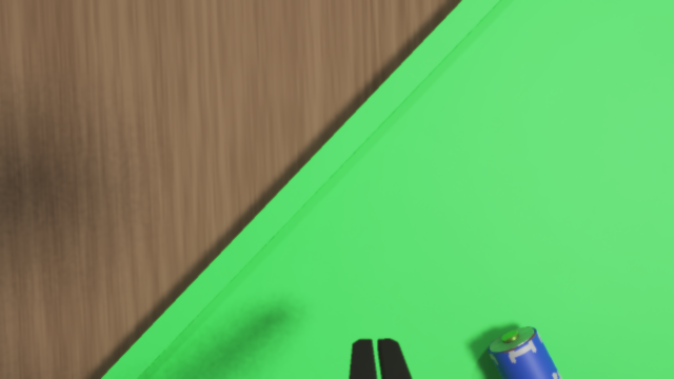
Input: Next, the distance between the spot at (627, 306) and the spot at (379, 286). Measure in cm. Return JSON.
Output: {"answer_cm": 6.9}
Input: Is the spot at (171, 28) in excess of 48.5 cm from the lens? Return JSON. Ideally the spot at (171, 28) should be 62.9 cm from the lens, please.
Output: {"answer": false}
